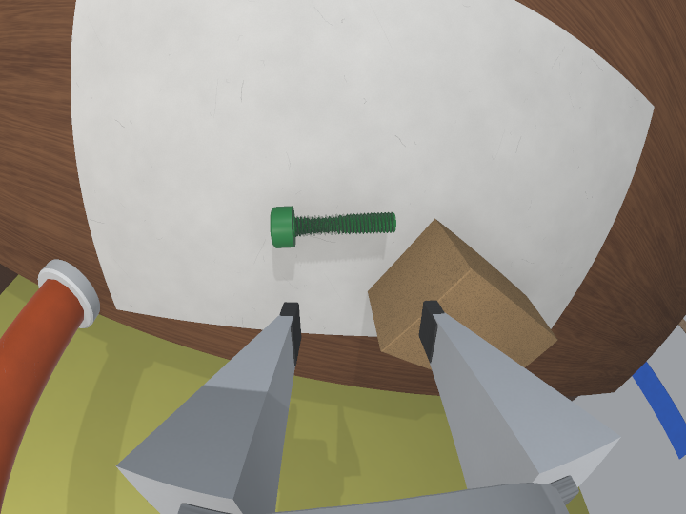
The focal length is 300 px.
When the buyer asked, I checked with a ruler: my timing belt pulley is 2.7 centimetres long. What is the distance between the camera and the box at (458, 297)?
18.9 centimetres
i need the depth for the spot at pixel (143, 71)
14.9 centimetres
